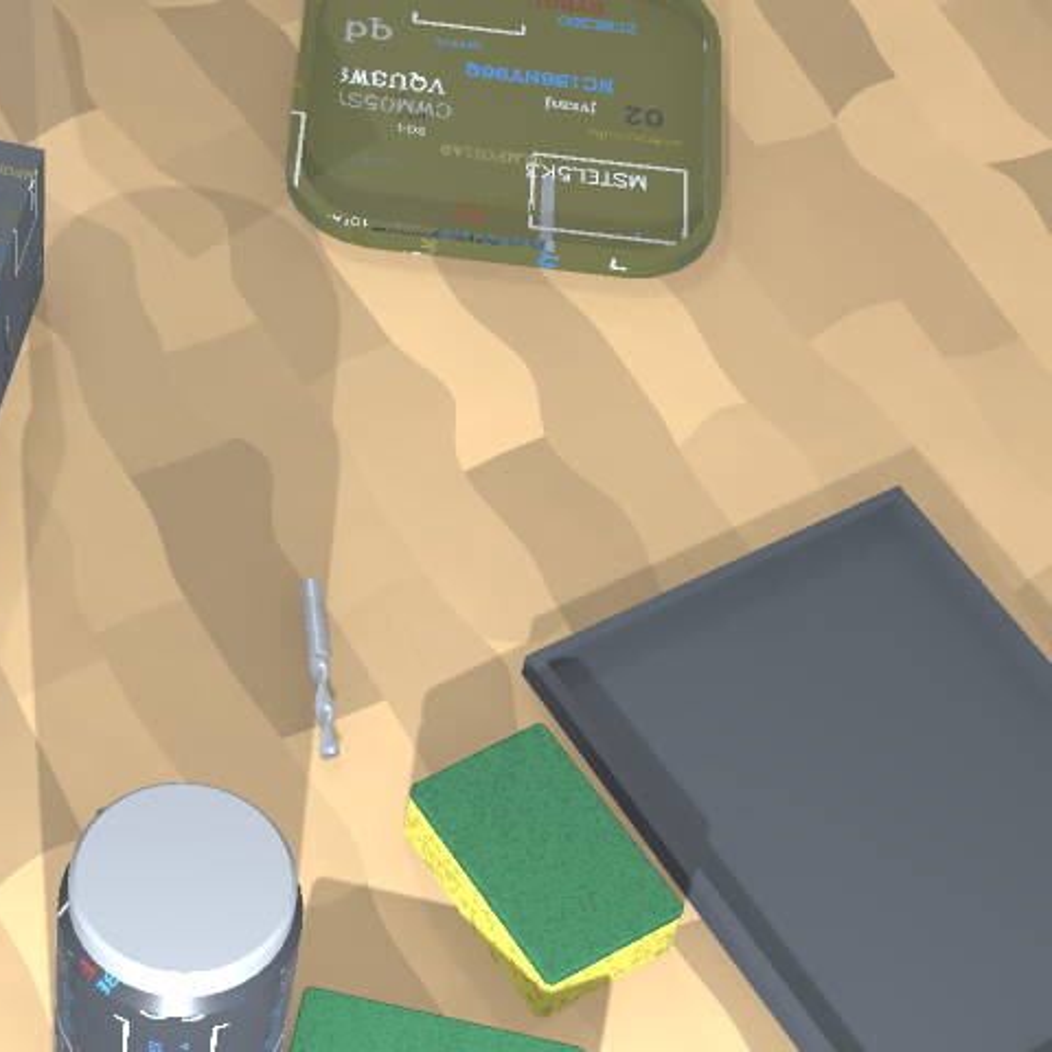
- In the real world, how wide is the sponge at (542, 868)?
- Approx. 0.068 metres
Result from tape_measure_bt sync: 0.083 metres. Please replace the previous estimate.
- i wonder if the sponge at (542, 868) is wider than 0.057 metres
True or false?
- True
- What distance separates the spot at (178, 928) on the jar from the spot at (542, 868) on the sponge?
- Approx. 0.241 metres
